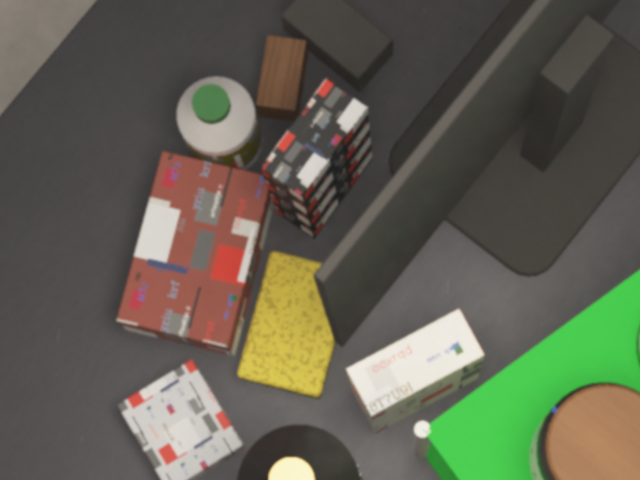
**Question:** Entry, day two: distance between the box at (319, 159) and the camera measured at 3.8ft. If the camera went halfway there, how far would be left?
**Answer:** That would be 1.9ft.

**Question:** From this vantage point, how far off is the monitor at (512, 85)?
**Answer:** Depth: 3.4ft.

